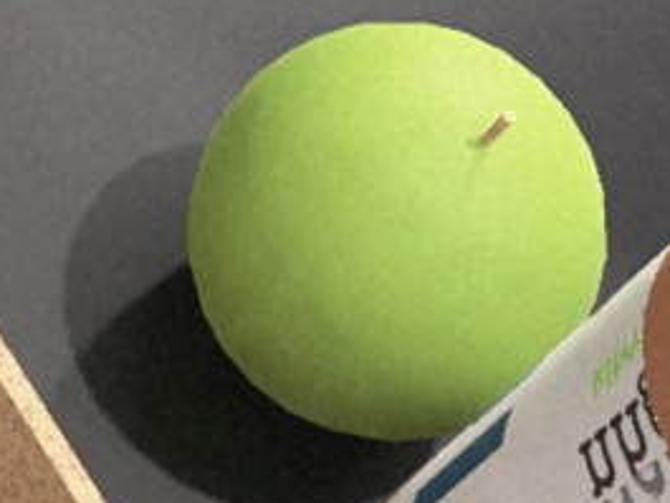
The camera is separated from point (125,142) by 85.4 centimeters.
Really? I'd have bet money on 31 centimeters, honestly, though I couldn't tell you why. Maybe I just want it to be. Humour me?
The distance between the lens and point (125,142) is 85.4 centimeters.
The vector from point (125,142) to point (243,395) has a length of 6 centimeters.
